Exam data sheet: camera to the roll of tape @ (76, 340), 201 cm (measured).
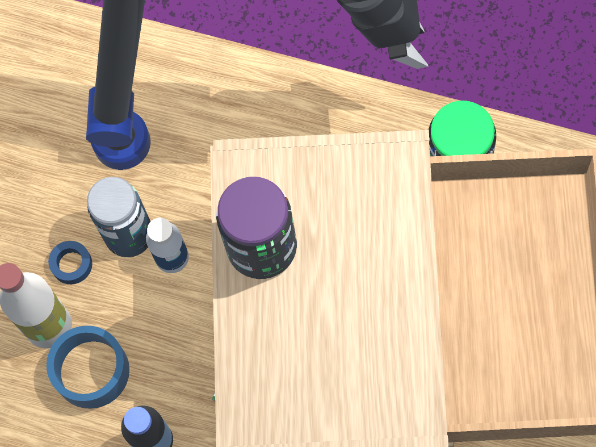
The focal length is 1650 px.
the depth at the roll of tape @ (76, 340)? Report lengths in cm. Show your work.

Depth = 201.0 cm (as stated)
So the depth is 201.0 cm.
